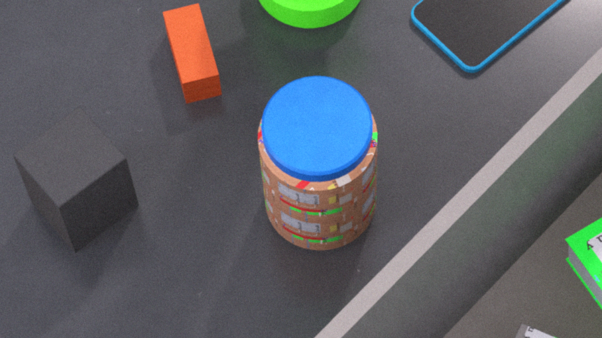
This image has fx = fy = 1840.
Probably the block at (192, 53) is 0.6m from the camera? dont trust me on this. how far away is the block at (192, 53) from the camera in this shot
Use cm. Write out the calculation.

Real size ≈ 3.0 cm
Edges: (173, 58), (210, 48)
Apparent size = √((210 − 173)² + (58 − 48)²) = 38 px
Depth = focal length × real size / apparent size = 1840 × 3.0 / 38 = 145.3 cm
